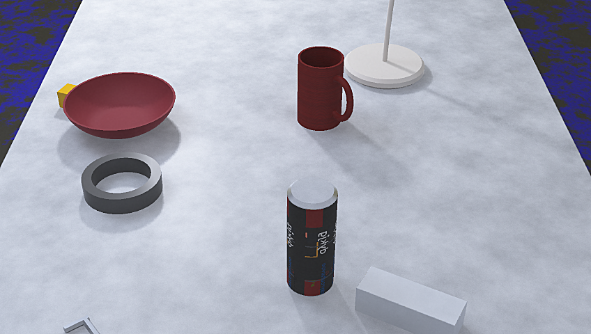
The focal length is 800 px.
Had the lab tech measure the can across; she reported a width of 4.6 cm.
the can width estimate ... 4.6 cm.
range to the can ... 75.5 cm.
